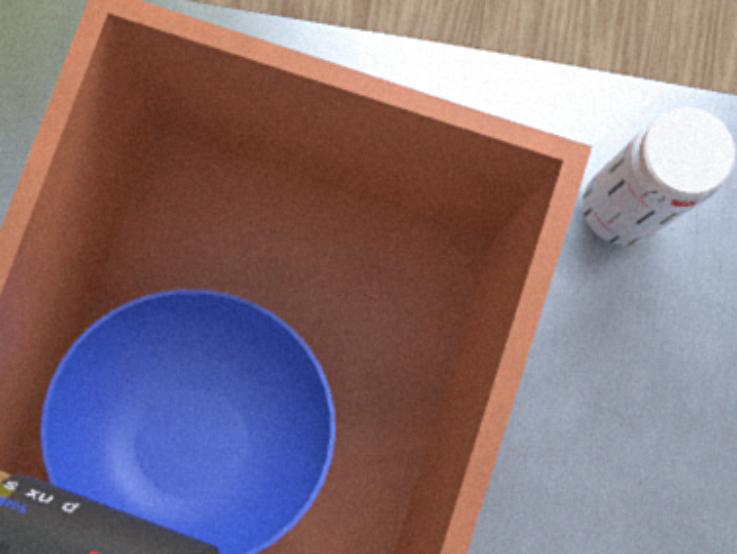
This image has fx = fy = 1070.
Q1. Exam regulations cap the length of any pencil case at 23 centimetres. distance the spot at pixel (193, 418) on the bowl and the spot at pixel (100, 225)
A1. 15 centimetres

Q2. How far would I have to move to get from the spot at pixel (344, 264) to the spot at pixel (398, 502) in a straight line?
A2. 18 centimetres

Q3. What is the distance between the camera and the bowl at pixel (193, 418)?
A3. 73 centimetres

